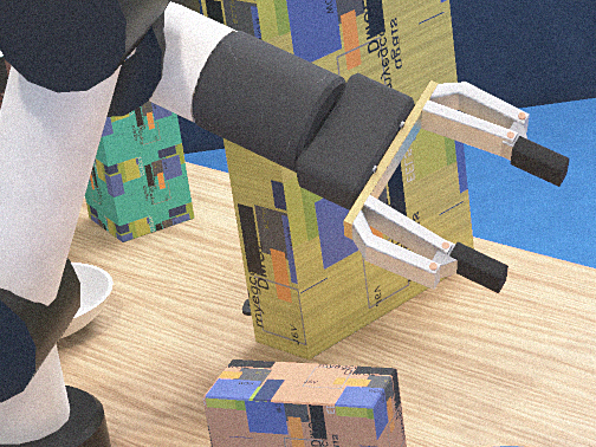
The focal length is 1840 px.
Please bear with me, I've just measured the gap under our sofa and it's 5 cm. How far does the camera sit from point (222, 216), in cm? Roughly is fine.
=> 157
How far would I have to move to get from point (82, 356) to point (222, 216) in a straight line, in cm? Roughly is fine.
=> 25
